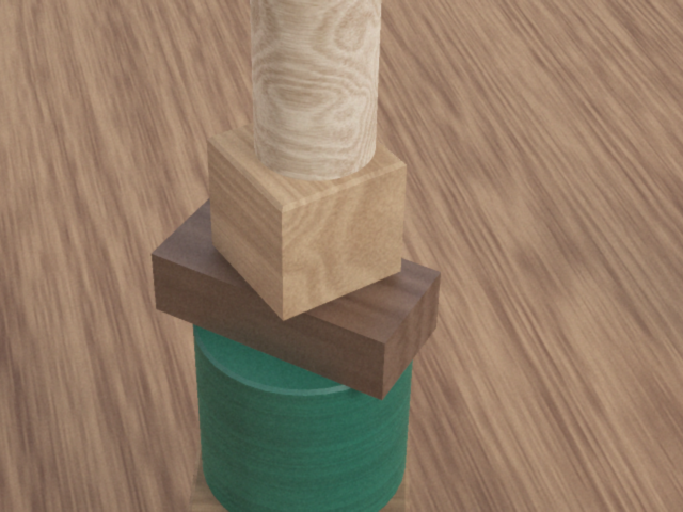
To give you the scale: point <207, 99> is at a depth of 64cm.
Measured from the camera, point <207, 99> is 64cm away.
